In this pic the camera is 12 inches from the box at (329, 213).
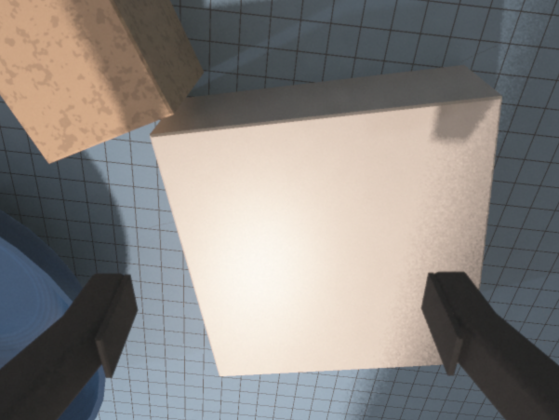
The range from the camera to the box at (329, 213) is 12 inches.
